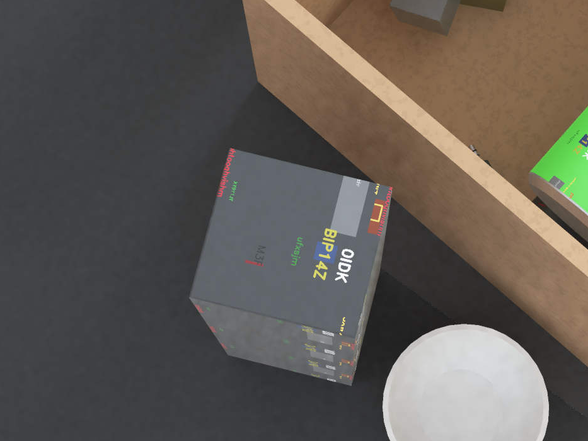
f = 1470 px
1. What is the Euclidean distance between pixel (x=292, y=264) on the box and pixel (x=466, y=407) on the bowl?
9.5 inches
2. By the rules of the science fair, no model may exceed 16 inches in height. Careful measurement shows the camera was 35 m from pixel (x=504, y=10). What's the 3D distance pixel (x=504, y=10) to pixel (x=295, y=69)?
6.5 inches
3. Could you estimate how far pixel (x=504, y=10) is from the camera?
I think there's been a mix-up: it looks like 34.6 inches, not 35 m.
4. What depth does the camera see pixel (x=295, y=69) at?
30.7 inches
